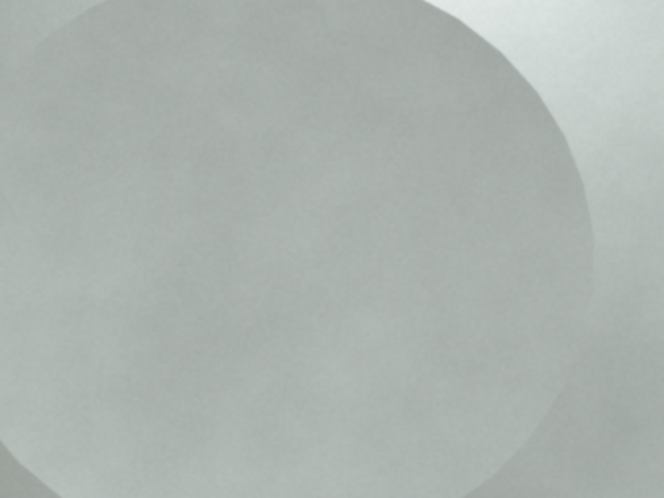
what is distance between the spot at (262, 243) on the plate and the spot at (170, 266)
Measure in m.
Roughly 0.019 metres
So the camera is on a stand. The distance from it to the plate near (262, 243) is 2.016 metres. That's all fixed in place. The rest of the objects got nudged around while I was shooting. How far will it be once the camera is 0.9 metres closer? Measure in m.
1.116 metres
